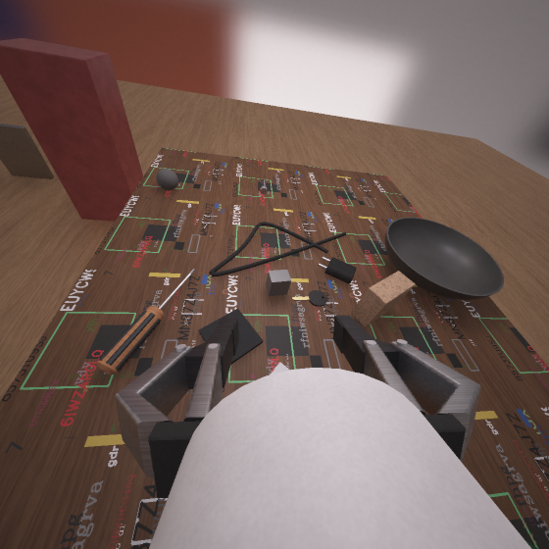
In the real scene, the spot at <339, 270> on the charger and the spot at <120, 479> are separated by 33.5 centimetres, point to point.
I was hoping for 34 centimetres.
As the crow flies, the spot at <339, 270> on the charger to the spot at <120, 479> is 33.5 centimetres.
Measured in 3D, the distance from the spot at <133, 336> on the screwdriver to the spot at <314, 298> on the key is 22.7 centimetres.
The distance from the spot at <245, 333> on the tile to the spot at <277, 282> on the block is 7.8 centimetres.
